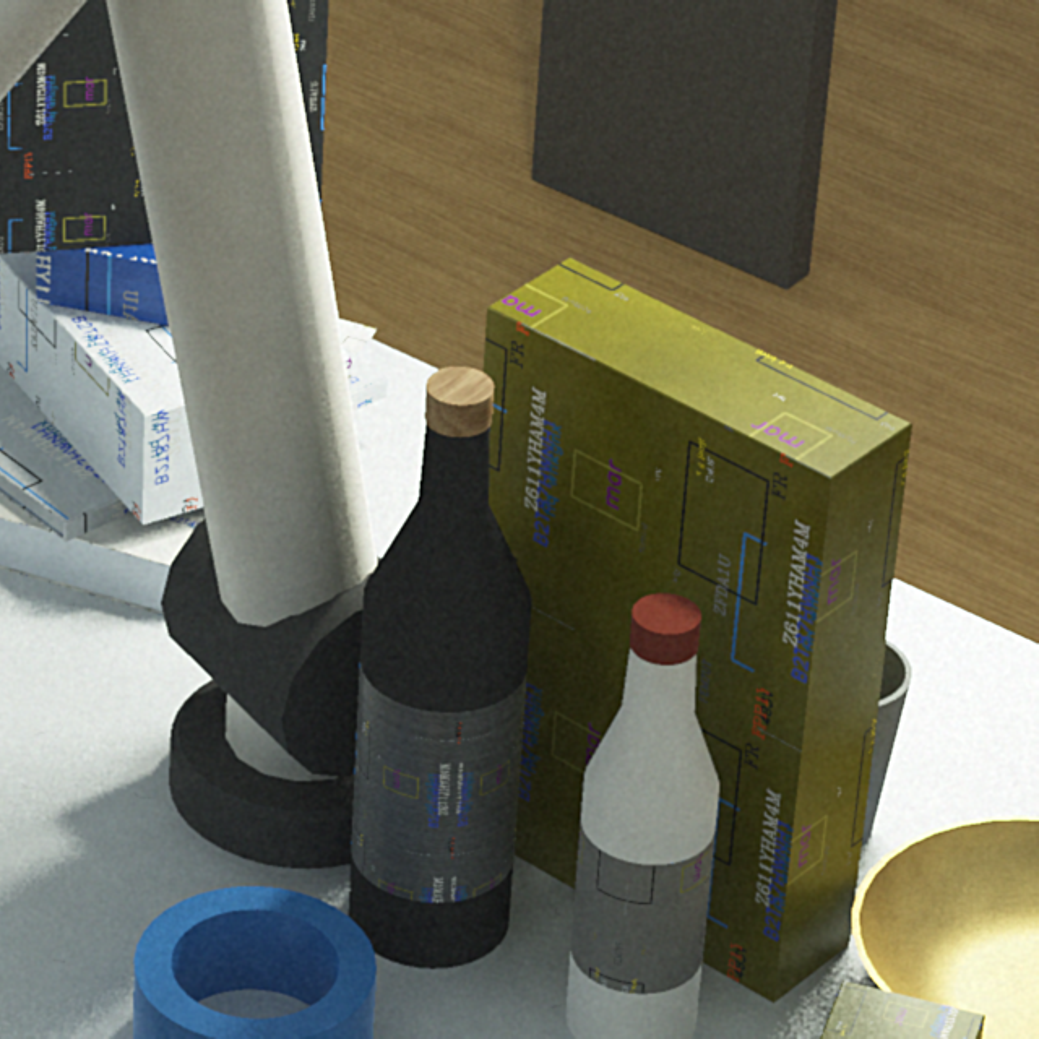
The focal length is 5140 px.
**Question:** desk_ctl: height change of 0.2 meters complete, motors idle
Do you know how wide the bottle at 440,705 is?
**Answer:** 0.07 meters

